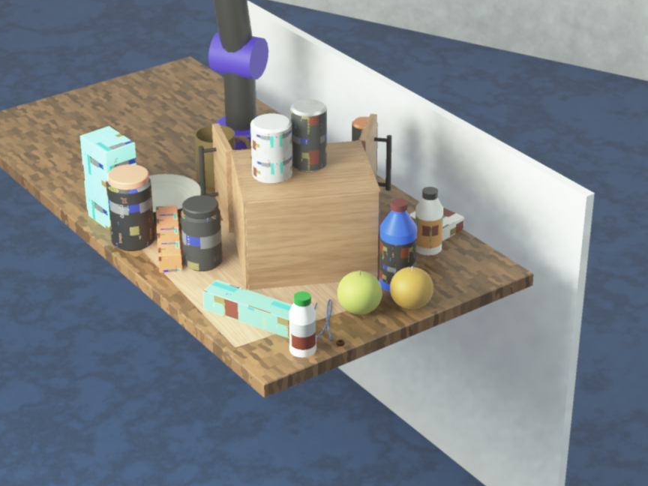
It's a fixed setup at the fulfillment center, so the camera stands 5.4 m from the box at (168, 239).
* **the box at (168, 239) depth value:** 5.4 m
